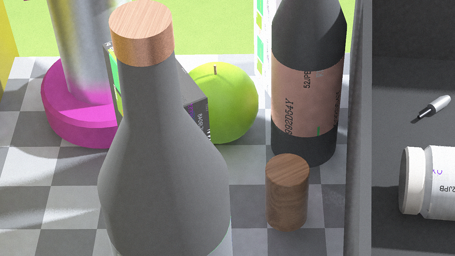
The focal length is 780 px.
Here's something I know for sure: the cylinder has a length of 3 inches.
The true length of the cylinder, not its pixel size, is 3 inches.
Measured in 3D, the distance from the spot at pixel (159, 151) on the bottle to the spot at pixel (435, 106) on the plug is 18 inches.
